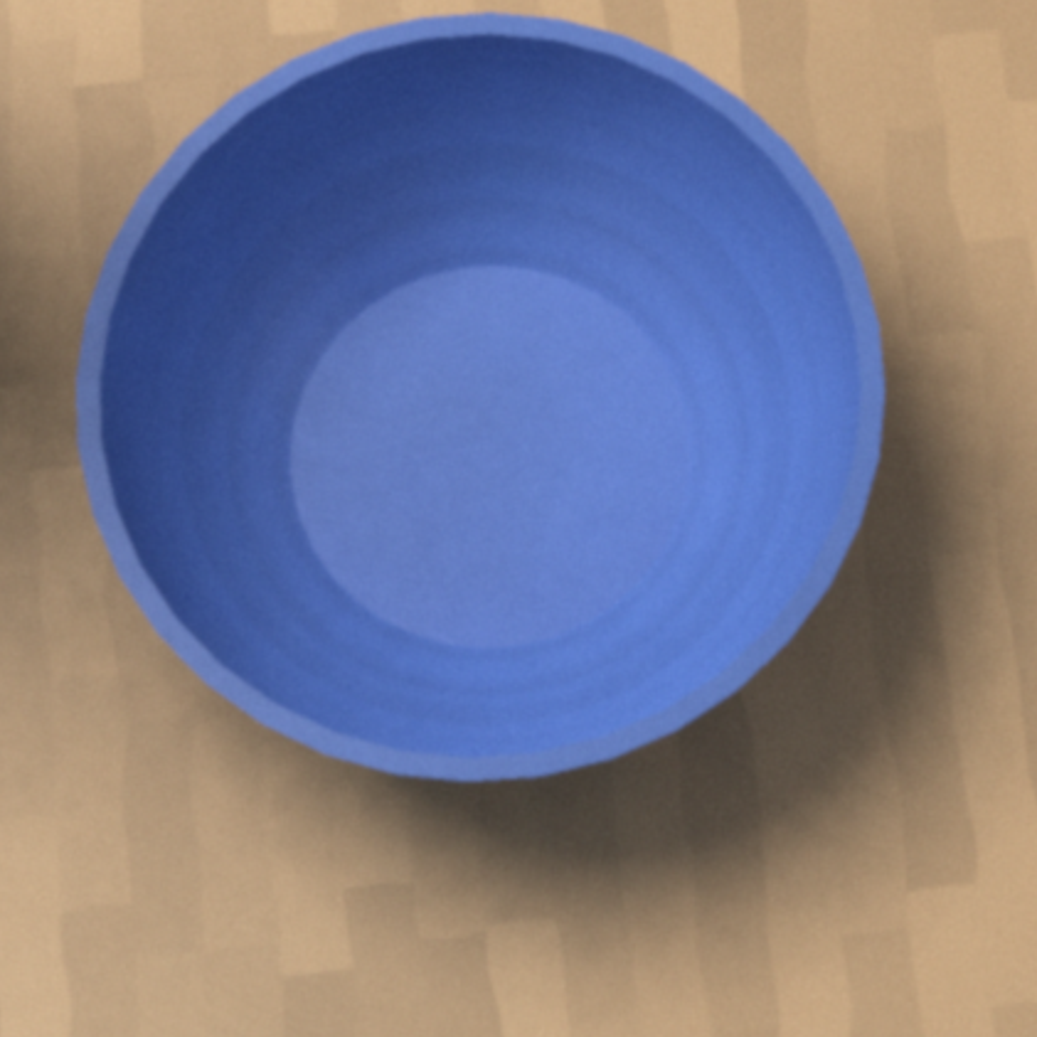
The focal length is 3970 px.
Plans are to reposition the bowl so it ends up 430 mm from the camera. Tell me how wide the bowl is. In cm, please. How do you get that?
Depth ≈ 50.4 cm
Edge pixels: (200, 676), (759, 117)
Span in the image = sqrt((759 - 200)^2 + (676 - 117)^2) = 791 px
True span = depth * span in the image / focal length = 50.4 * 791 / 3970 = 10.0 cm
